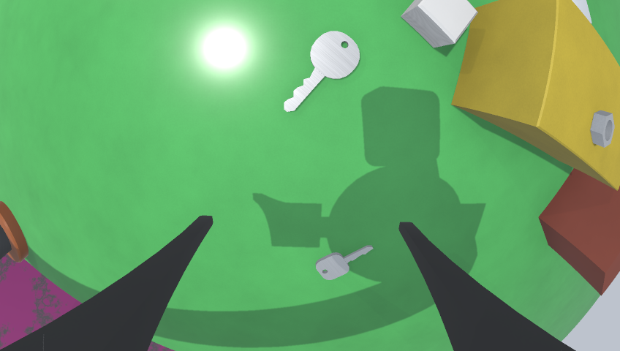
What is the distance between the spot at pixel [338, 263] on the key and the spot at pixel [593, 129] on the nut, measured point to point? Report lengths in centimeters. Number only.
18
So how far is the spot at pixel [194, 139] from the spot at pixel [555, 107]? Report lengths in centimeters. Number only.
18.5
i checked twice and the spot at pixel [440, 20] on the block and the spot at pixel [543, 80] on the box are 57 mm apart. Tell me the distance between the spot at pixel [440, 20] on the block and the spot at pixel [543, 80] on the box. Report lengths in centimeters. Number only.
5.7
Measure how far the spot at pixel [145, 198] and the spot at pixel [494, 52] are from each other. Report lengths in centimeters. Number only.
23.7
